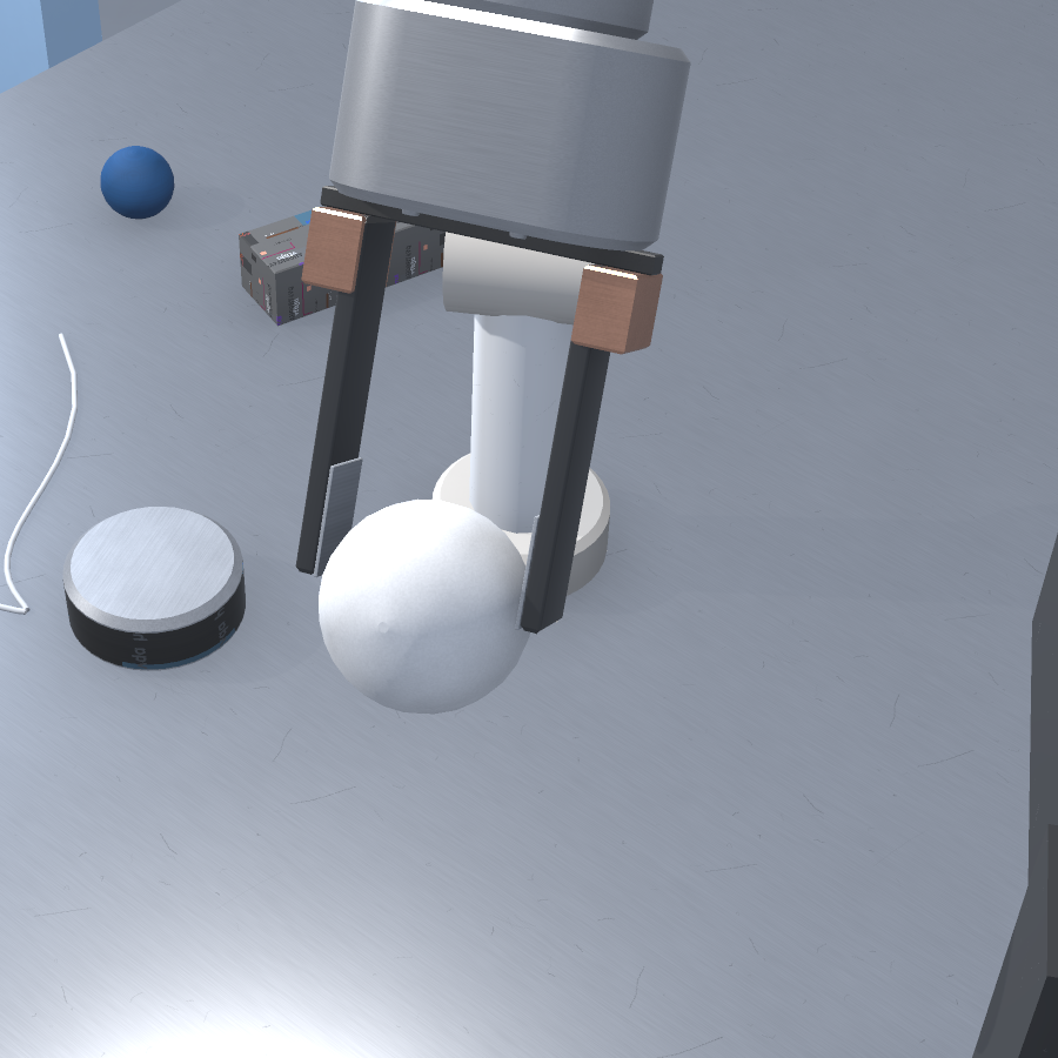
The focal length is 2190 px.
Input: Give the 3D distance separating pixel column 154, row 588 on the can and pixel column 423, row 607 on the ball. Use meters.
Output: About 0.42 metres
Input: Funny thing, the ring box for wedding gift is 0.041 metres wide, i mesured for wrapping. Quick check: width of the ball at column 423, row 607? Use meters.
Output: About 0.061 metres
